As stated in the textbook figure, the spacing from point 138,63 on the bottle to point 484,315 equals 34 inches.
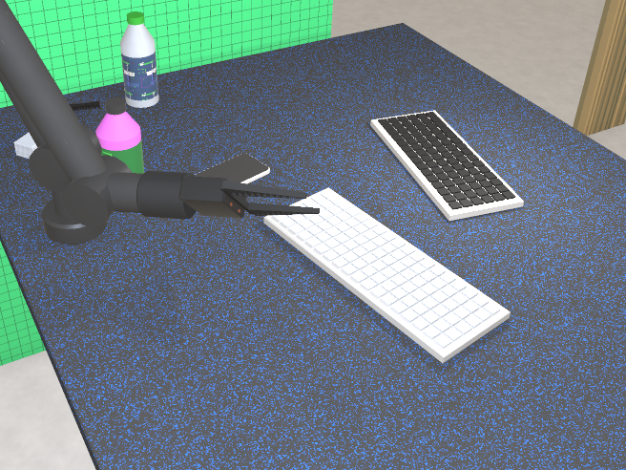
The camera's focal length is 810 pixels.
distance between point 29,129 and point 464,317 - 27.9 inches
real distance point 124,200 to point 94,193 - 1.7 inches
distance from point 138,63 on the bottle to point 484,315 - 34 inches
